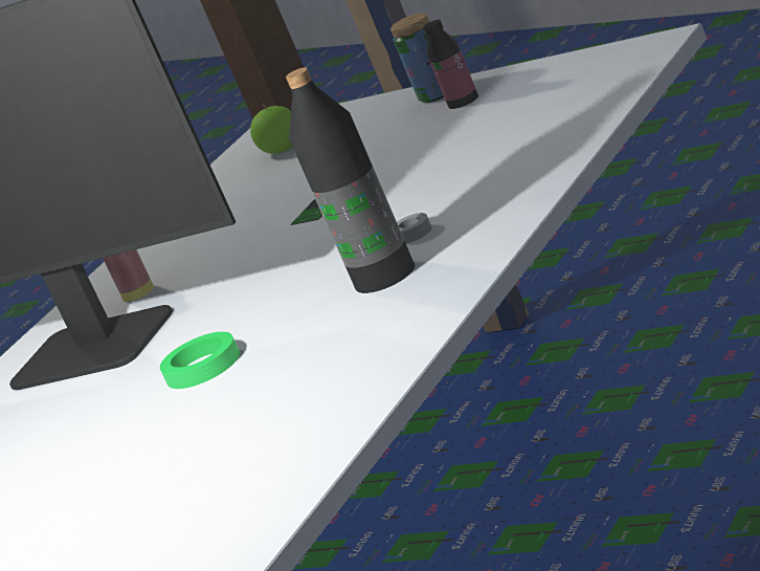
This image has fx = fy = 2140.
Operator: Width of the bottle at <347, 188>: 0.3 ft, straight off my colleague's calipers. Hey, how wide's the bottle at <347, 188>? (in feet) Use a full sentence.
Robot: The bottle at <347, 188> has a width of 0.3 ft.
